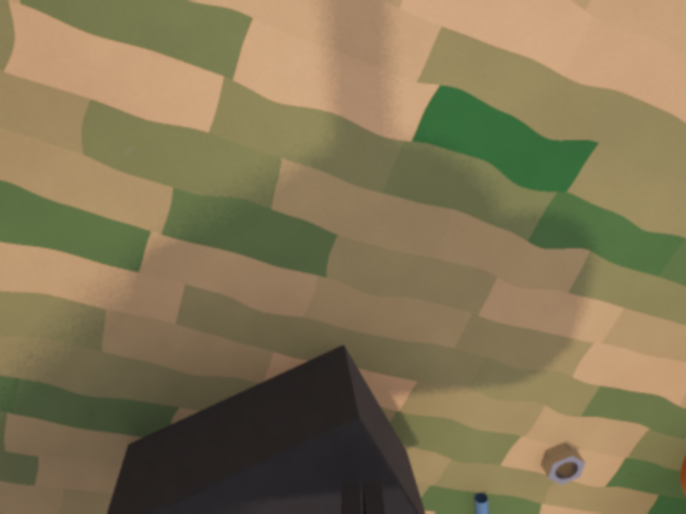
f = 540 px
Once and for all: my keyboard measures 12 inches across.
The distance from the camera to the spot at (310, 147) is 5.7 inches.
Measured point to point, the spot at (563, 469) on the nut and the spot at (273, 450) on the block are 4.9 inches apart.
